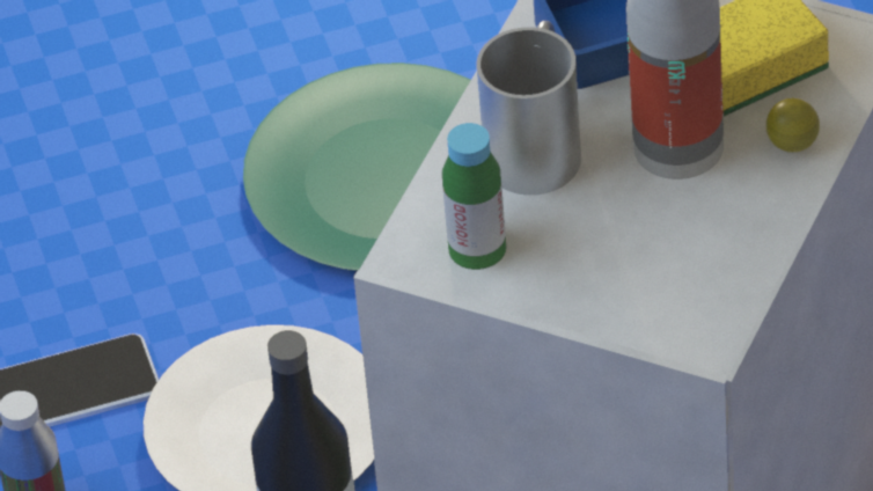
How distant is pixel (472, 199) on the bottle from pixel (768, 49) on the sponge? 0.28 metres
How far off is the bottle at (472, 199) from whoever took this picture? 3.62 metres
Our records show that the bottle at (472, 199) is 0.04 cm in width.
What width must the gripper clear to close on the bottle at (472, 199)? It looks closer to 0.04 metres, so I'd double-check that 0.04 cm.
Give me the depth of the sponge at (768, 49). 3.75 metres
